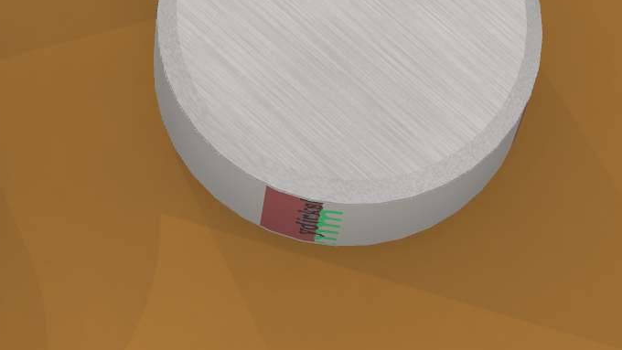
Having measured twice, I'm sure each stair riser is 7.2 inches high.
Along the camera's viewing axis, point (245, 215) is 28.4 inches out.
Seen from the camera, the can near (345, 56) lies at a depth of 27.8 inches.
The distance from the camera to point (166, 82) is 27.9 inches.
